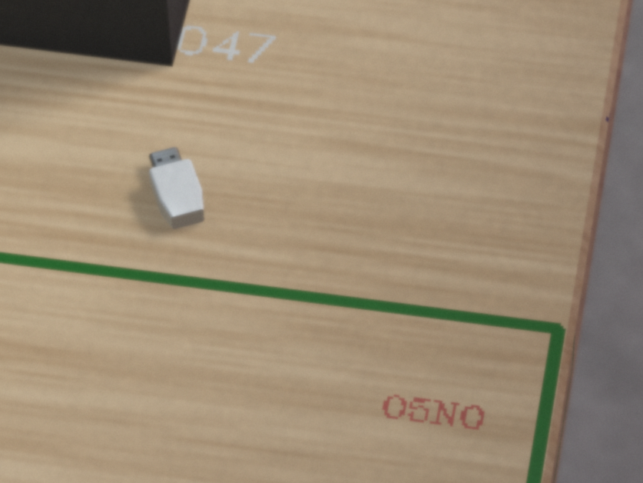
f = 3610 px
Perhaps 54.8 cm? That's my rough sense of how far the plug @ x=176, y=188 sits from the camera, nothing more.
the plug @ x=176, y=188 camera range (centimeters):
96.6
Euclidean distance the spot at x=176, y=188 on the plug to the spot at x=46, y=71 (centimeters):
6.1
